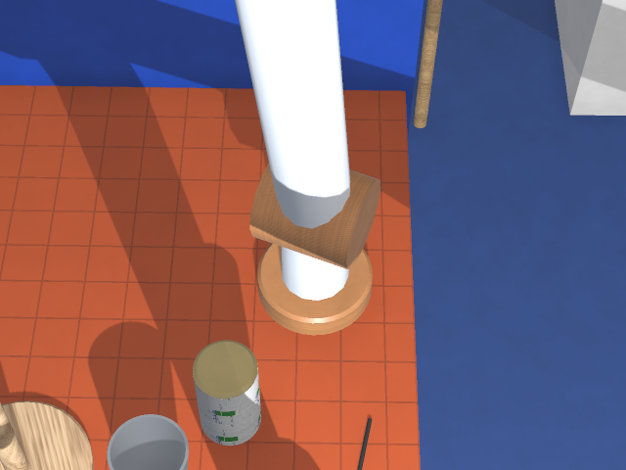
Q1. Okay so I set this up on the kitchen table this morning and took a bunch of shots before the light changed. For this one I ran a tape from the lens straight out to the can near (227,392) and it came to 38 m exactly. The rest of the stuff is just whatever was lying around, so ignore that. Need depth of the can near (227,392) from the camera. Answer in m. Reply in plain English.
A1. It looks closer to 1.21 m, so I'd double-check that 38 m.

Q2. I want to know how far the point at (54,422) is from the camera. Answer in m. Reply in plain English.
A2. Somewhere near 1.3 m.

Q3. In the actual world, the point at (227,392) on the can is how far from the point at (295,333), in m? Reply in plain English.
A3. ~0.19 m

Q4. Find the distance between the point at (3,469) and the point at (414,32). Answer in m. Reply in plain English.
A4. That's roughly 0.71 m.

